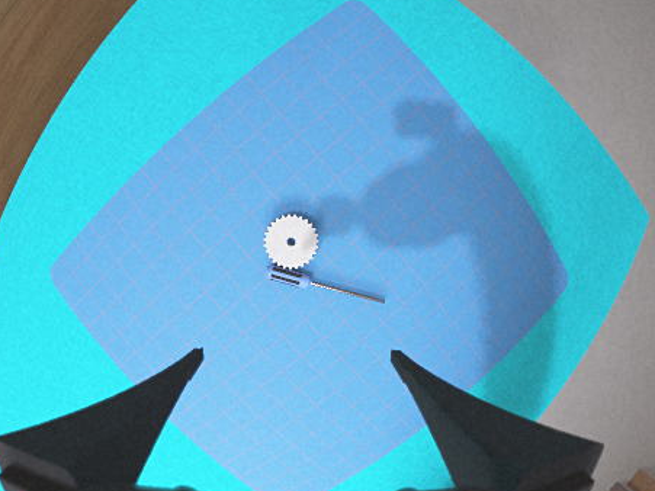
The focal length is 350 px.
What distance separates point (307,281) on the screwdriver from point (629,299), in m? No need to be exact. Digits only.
1.88

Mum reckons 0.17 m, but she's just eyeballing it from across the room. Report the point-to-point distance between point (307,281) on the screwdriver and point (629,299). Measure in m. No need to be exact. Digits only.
1.88

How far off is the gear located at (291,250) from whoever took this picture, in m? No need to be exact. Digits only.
0.31

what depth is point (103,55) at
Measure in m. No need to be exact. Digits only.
0.28

